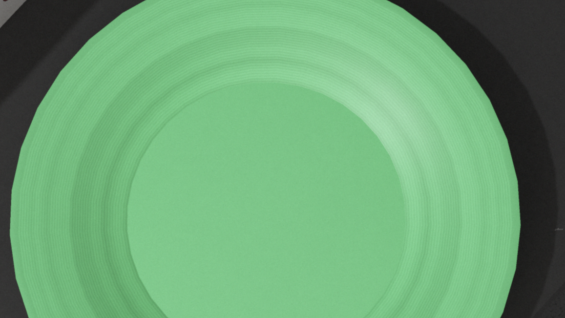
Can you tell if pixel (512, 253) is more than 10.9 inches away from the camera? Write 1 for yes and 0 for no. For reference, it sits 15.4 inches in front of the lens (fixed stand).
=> 1
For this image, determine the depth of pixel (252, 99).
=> 16.7 inches
